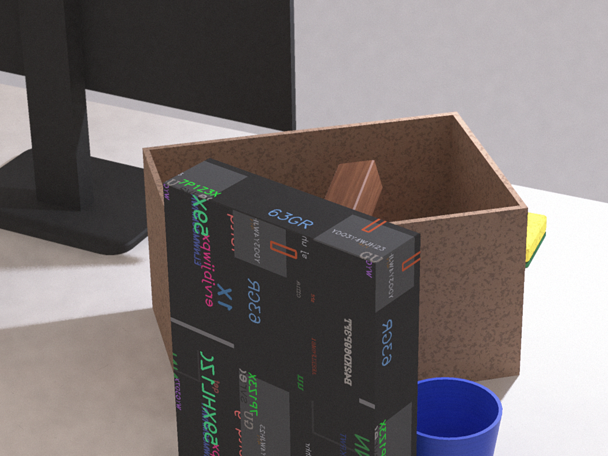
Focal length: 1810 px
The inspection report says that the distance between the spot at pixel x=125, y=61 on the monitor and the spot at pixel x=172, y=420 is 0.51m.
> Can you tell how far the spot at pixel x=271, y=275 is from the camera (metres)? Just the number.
1.63
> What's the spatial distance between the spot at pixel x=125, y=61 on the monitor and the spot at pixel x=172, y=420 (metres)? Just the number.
0.51
